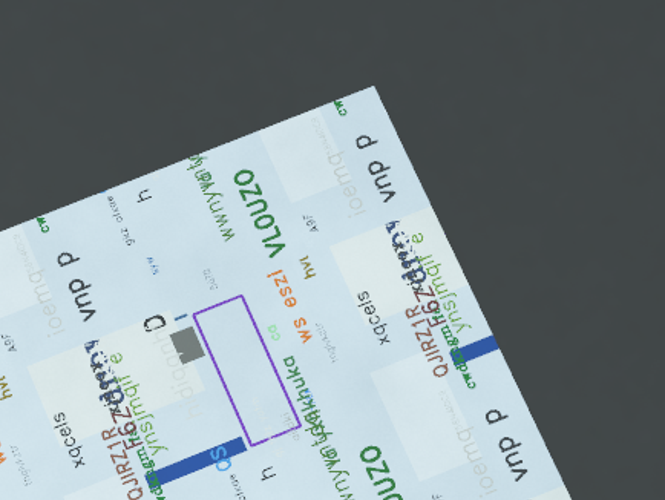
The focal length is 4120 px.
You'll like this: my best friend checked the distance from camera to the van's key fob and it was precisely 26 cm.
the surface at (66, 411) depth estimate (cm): 137
